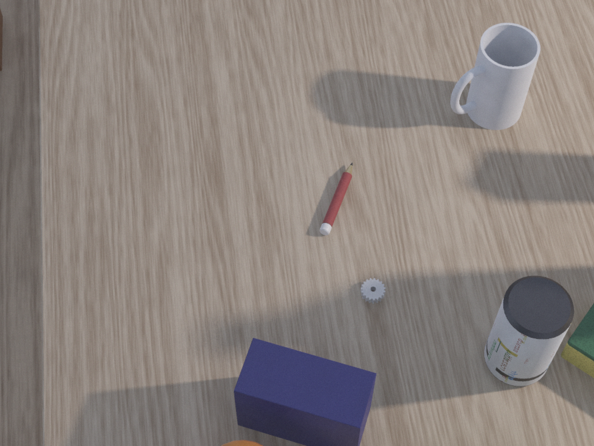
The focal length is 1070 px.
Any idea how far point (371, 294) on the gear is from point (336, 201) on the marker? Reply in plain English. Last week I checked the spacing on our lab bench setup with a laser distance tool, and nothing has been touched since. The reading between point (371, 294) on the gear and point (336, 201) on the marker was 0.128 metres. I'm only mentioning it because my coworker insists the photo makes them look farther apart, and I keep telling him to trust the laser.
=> It comes to 0.128 metres.
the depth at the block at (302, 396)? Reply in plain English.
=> That's 1.054 metres.
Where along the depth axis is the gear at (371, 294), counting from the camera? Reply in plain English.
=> Depth: 1.212 metres.
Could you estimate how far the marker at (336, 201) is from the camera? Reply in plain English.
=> Depth: 1.272 metres.
